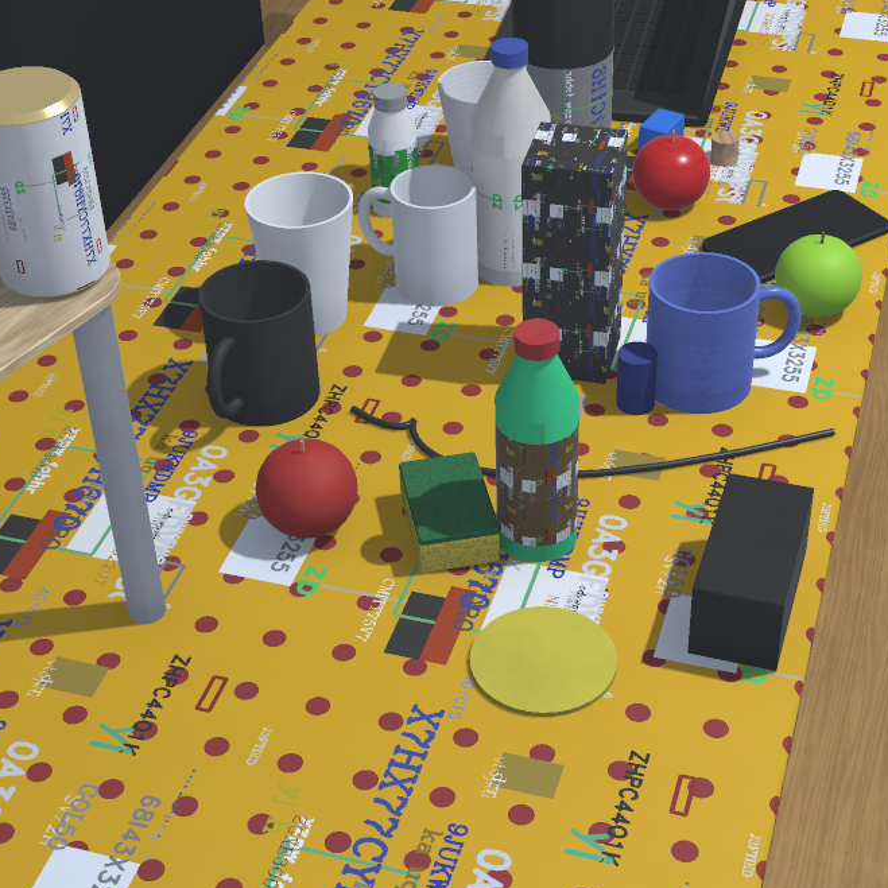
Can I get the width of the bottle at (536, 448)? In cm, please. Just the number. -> 5.5
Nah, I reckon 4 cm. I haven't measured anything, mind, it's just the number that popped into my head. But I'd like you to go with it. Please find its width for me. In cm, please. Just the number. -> 5.5
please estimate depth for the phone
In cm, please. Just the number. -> 157.5
